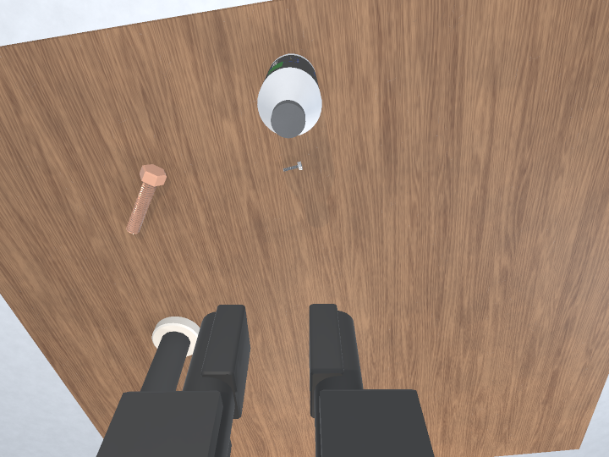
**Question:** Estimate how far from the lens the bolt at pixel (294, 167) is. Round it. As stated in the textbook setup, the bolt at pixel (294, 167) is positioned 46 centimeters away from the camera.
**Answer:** 46 centimeters

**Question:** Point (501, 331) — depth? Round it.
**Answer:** About 61 centimeters

